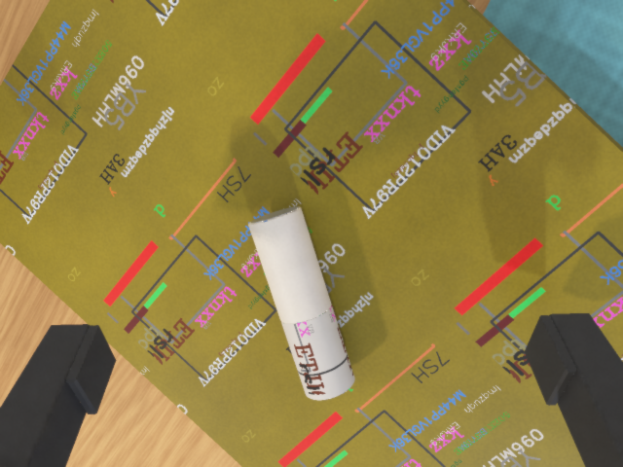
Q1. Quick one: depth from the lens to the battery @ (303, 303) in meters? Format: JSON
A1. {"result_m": 0.119}

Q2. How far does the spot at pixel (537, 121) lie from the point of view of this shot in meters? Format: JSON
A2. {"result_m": 0.112}

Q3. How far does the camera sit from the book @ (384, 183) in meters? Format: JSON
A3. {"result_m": 0.122}

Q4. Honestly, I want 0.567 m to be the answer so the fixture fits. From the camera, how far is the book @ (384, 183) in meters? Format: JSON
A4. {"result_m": 0.122}

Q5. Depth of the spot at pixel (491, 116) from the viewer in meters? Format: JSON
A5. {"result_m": 0.114}

